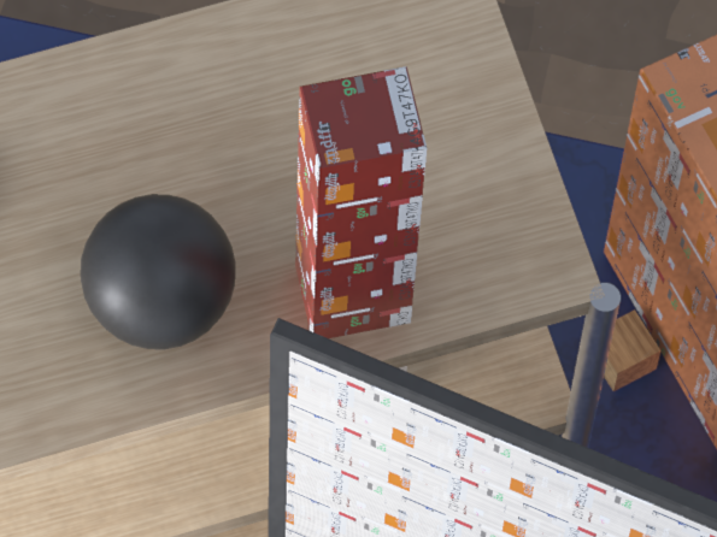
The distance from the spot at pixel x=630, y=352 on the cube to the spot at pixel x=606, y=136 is 1.06 metres.
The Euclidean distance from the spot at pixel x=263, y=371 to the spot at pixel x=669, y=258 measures 0.33 metres.
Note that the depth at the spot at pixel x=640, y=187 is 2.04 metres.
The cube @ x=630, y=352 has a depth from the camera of 2.11 metres.
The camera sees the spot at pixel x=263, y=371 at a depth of 1.79 metres.
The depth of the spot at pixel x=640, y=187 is 2.04 metres.
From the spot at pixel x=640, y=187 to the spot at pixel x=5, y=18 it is 0.38 metres.
